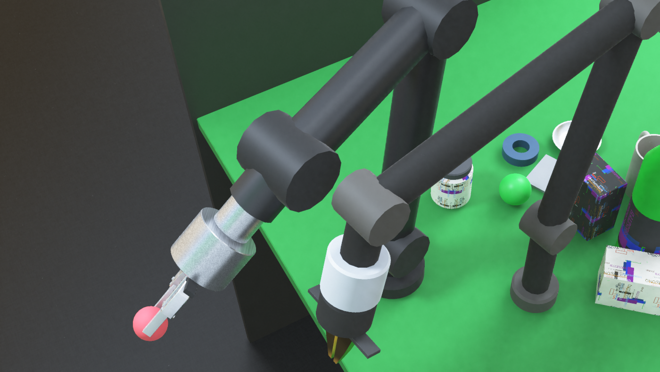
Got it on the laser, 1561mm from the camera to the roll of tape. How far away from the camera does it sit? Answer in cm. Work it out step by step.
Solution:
Distance from the camera ≈ 156.1 cm (your figure)
No estimate is needed, so the answer is 156.1 cm.
